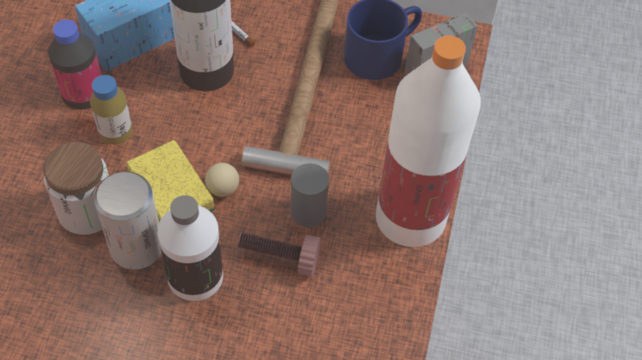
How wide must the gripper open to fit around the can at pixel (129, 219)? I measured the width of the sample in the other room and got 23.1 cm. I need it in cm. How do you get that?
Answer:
Depth ≈ 105.8 cm
Endpoints: (103, 228), (156, 212)
Size in the image = √((156 − 103)² + (228 − 212)²) = 55 px
Focal length ≈ 930 px
Real size = depth × size in the image ÷ focal length = 105.8 × 55 ÷ 930 = 6.3 cm
